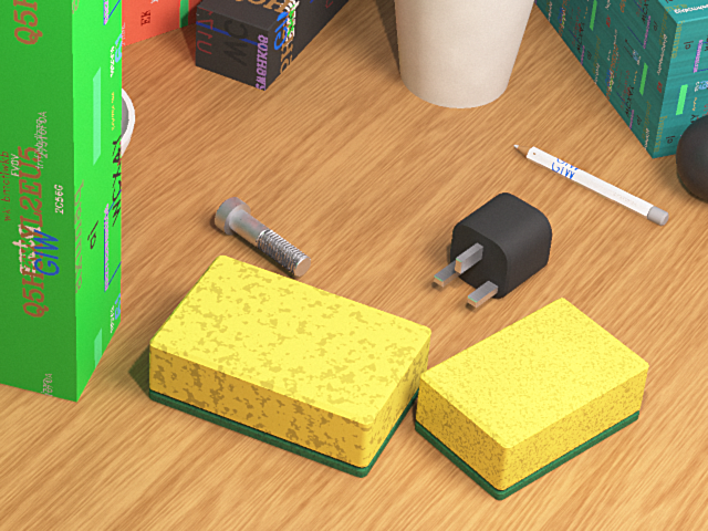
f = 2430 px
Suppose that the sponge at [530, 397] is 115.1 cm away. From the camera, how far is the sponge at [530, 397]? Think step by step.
Depth ≈ 115.1 cm (your figure)
There's nothing to calculate: the depth is 115.1 cm.
